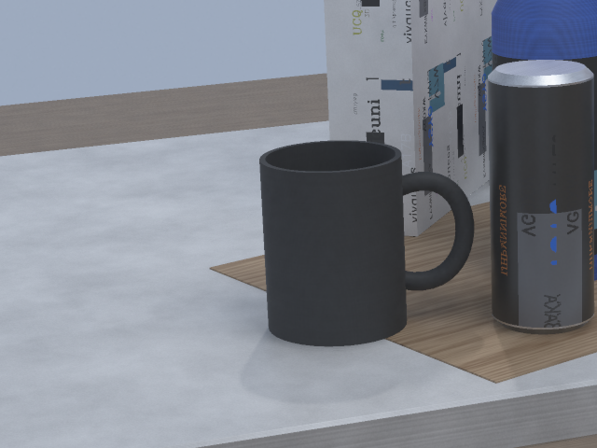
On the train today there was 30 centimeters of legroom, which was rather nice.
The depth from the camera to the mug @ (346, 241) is 86.9 centimeters.
